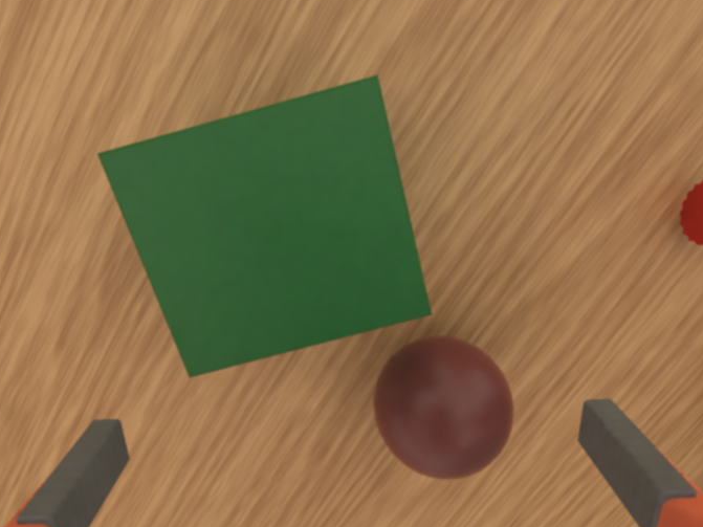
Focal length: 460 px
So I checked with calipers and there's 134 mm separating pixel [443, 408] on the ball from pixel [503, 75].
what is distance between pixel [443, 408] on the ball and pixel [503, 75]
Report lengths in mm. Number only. 134
